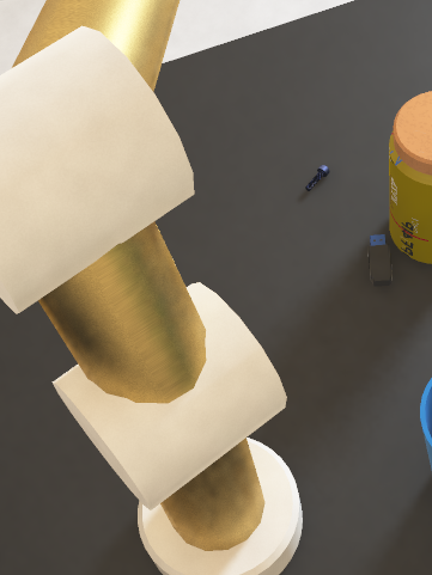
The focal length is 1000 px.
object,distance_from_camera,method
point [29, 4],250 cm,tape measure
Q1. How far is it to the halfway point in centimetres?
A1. 125 cm.

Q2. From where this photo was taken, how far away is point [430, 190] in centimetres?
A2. 79 cm.

